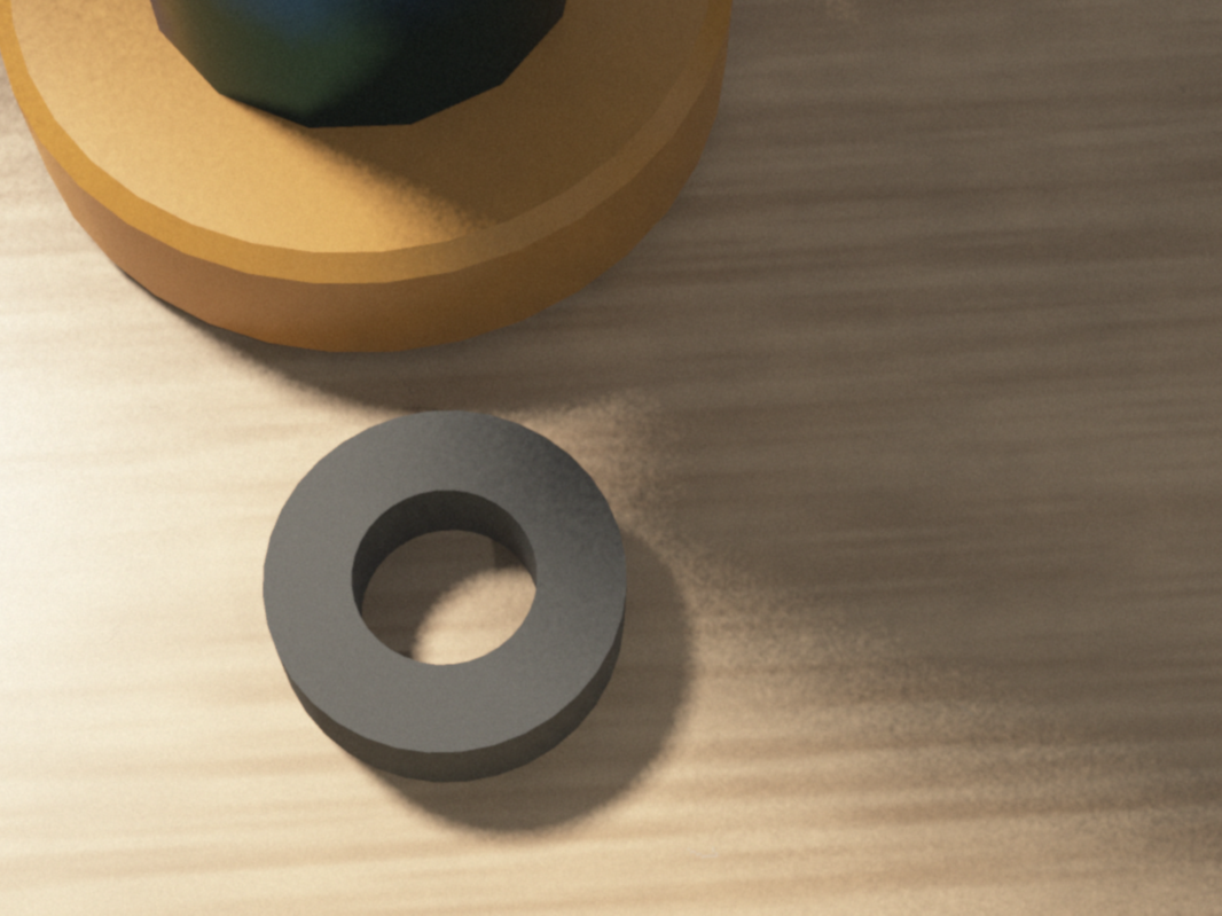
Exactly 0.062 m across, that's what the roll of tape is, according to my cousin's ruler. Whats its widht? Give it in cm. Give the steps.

Physical span = 6.2 cm (as stated)
So the width is 6.2 cm.
